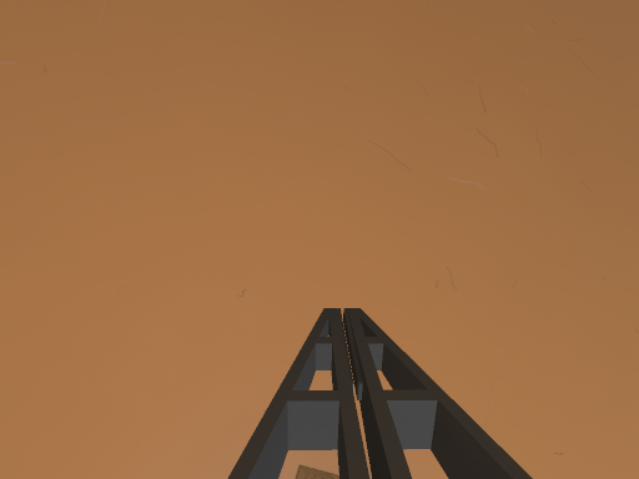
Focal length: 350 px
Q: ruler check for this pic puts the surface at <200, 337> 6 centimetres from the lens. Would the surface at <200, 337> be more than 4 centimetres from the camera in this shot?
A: yes
